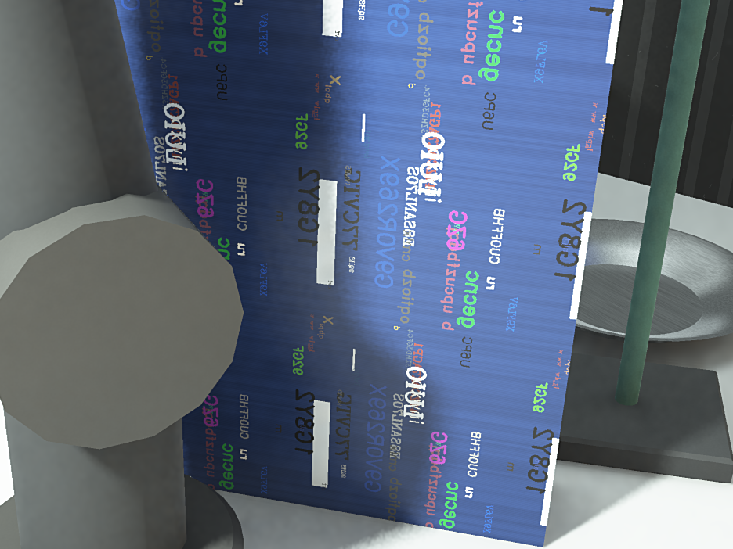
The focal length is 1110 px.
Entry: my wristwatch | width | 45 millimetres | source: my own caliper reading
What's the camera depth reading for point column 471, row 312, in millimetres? approx. 457 millimetres
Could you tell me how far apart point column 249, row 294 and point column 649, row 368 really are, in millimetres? approx. 255 millimetres
